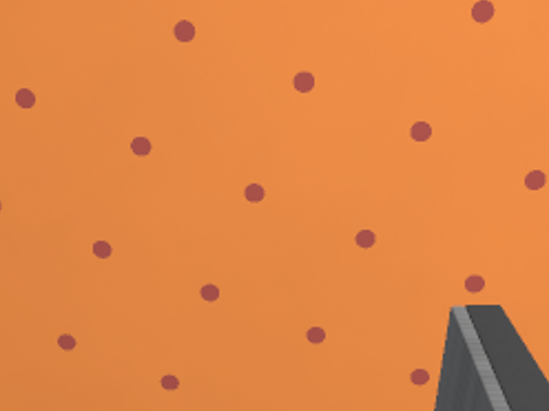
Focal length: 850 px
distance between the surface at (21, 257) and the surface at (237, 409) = 0.11 m
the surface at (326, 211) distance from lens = 0.322 m
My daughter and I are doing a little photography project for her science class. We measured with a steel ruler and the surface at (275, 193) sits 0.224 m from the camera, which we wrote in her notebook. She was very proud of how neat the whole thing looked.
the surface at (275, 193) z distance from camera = 0.224 m
